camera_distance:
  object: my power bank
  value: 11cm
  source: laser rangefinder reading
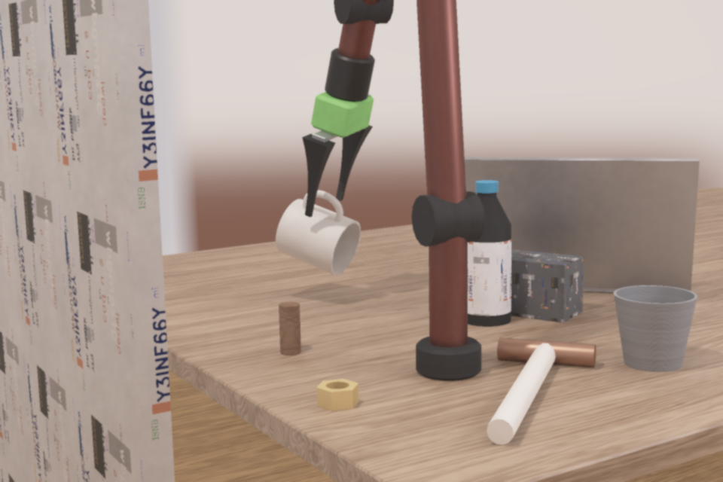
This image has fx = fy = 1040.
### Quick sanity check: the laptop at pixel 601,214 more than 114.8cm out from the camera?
Yes

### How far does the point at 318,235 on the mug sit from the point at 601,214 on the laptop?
The 3D distance between the point at 601,214 on the laptop and the point at 318,235 on the mug comes to 40.4cm.

